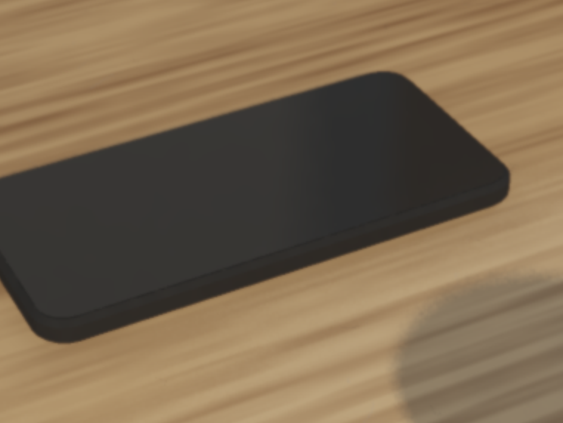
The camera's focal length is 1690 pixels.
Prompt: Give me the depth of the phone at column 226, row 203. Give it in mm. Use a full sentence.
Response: The distance from the camera to the phone at column 226, row 203 is 460 millimeters.

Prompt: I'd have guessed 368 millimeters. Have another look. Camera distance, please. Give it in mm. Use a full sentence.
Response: Seen from the camera, the phone at column 226, row 203 lies at a depth of 460 millimeters.

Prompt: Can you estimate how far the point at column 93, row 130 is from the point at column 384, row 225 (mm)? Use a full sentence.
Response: The 3D distance between the point at column 384, row 225 and the point at column 93, row 130 comes to 101 millimeters.

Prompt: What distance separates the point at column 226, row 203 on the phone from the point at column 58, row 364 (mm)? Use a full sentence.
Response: The 3D distance between the point at column 226, row 203 on the phone and the point at column 58, row 364 comes to 70 millimeters.

